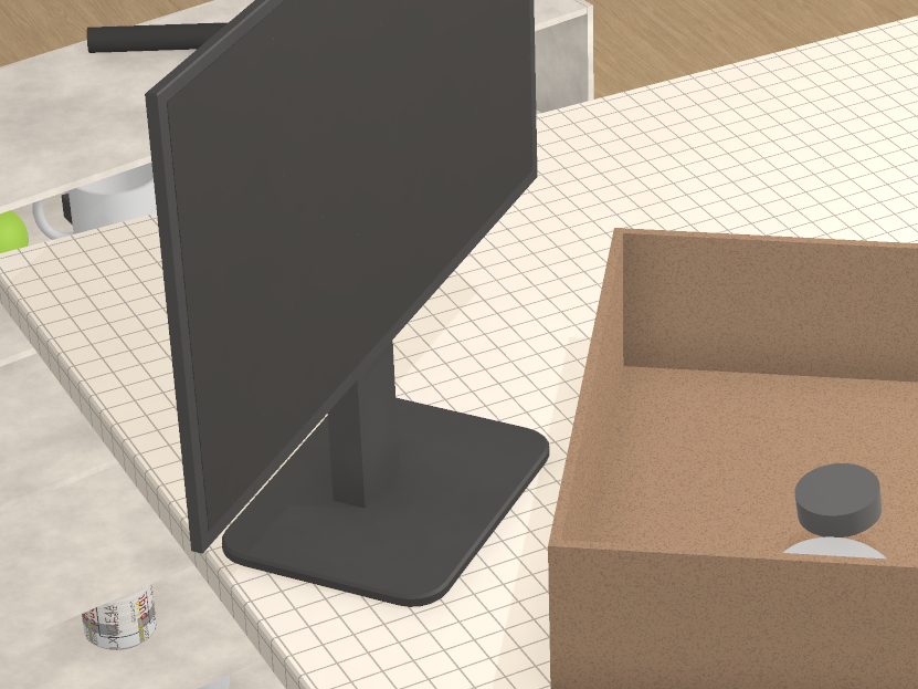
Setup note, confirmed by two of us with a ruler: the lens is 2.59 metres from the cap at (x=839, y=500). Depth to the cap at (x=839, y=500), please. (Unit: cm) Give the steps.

Depth ≈ 259.0 cm (your figure)
Answer: 259.0 cm
